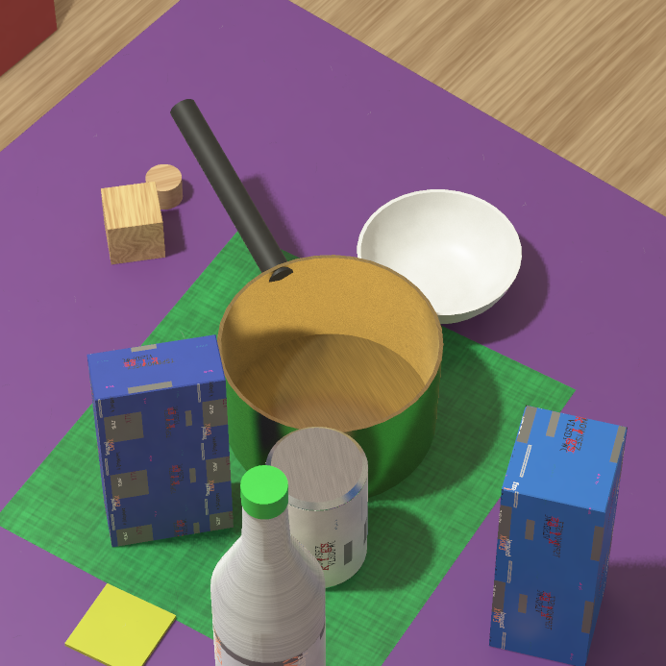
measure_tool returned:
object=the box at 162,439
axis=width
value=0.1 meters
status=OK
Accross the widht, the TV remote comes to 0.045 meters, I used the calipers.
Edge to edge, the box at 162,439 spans 0.1 meters.
